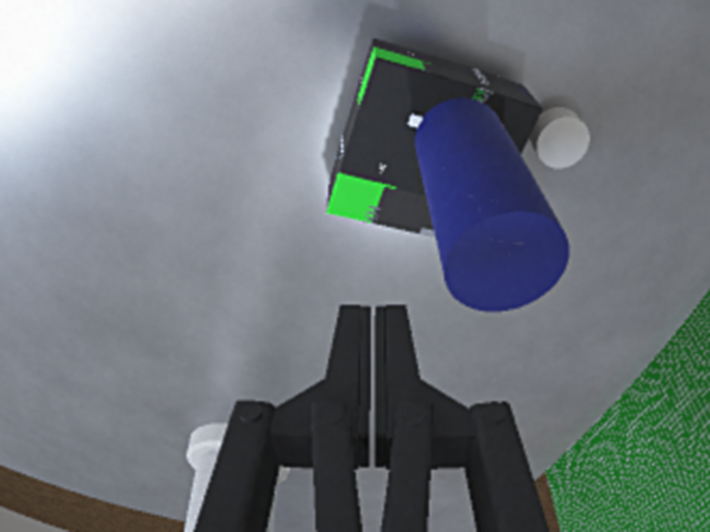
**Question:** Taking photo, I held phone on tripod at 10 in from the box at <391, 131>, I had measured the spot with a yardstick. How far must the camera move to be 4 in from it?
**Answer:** Going by the figure you gave, it's 6 in.

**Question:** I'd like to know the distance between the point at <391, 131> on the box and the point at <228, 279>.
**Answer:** It comes to 7.2 in.

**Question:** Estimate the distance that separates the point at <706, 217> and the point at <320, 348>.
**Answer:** It comes to 13.3 in.

